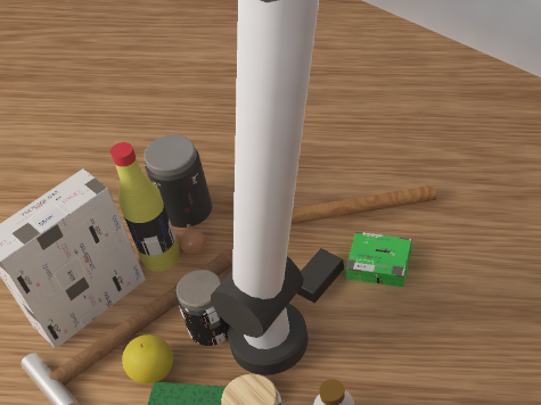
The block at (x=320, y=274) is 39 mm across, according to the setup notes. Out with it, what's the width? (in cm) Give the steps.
Physical size ≈ 3.9 cm (from the question)
So the width is 3.9 cm.
